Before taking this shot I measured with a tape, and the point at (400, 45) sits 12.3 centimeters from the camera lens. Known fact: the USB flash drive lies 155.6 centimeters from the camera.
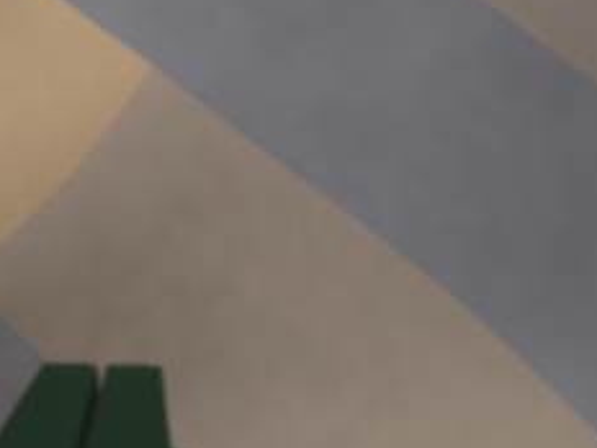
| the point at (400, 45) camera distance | 12.3 centimeters |
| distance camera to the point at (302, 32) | 12.2 centimeters |
